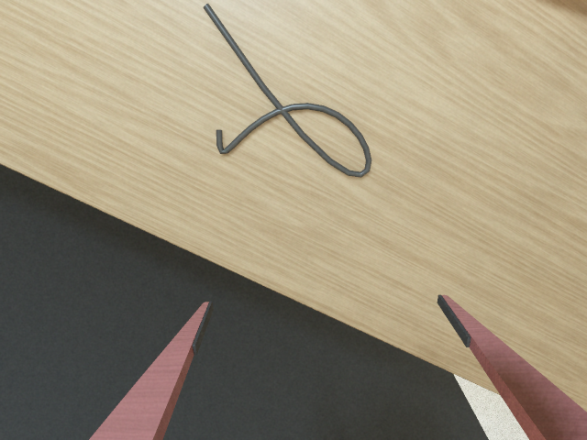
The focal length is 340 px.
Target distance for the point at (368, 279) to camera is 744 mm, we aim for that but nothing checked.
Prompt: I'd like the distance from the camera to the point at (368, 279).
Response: approximately 355 mm

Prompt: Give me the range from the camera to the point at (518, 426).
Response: approximately 1382 mm

